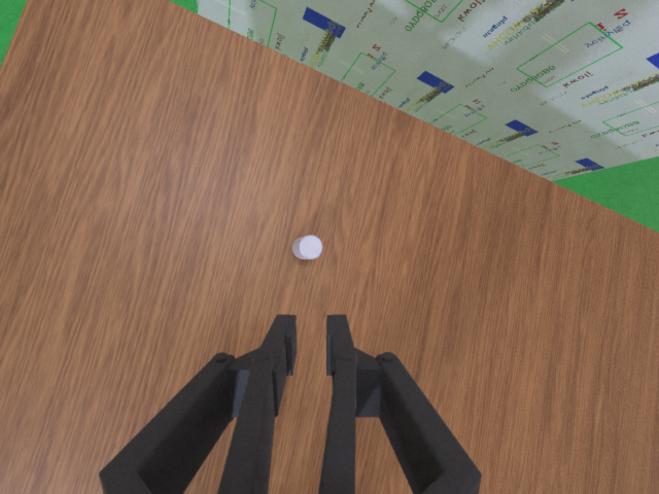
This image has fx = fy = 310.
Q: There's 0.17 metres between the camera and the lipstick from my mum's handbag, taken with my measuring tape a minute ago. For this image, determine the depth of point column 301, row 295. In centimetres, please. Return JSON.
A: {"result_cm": 28.1}
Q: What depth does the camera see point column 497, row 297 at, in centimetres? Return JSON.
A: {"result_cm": 36.3}
